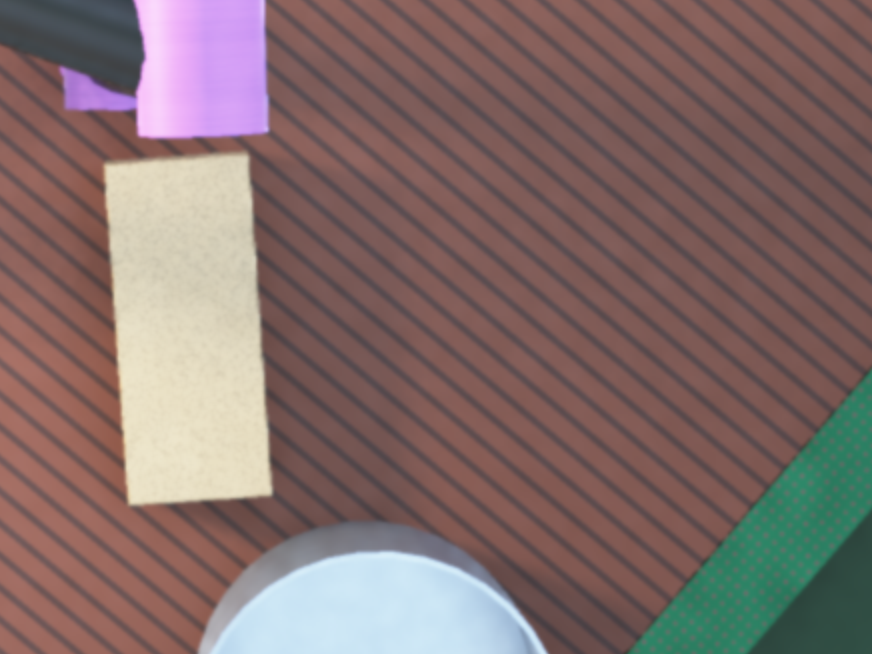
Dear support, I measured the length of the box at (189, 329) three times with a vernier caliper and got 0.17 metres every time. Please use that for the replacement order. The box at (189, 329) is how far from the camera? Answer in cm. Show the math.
True size = 17.0 cm (as stated)
Edge pixels: (176, 156), (200, 499)
Size in pixels = sqrt((200 - 176)**2 + (499 - 156)**2) = 344 px
Focal length ~ 3100 px
Distance = focal length * true size / size in pixels = 3100 * 17.0 / 344 = 153.2 cm
